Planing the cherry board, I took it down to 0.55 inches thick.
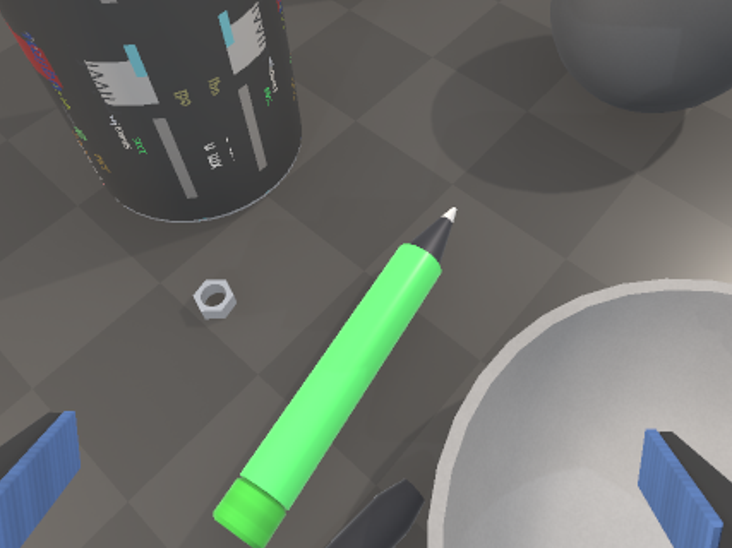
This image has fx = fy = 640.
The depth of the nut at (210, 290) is 7 inches.
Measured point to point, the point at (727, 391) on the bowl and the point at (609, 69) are 4 inches apart.
